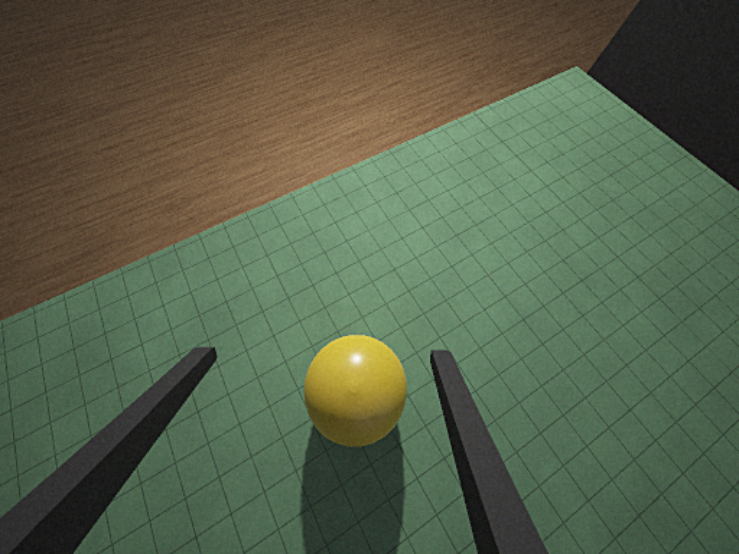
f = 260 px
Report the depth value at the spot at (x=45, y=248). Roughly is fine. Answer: 0.91 m
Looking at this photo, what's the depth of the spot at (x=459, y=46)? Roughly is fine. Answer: 1.35 m
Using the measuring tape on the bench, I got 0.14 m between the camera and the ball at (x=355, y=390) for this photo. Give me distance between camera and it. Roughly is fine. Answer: 0.14 m
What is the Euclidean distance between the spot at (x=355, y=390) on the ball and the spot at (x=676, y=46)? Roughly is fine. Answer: 0.52 m
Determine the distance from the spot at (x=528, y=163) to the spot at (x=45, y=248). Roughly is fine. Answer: 1.41 m
